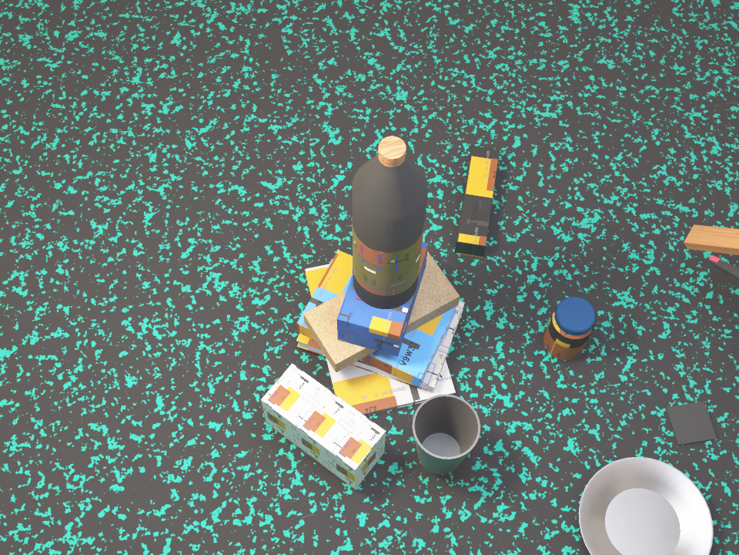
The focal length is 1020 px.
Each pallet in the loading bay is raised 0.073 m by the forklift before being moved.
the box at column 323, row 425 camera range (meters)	1.363
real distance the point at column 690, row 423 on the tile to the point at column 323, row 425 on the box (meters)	0.531
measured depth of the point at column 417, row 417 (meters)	1.361
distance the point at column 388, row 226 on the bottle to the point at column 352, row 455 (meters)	0.342
